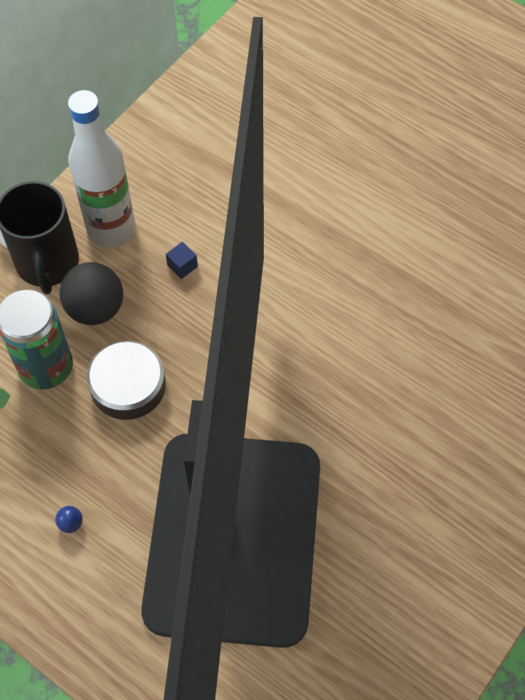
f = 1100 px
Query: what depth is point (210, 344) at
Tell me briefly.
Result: Close to 759 mm.
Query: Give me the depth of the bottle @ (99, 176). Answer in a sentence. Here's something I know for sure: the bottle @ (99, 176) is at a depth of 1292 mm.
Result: No need to estimate: it's 1292 mm.
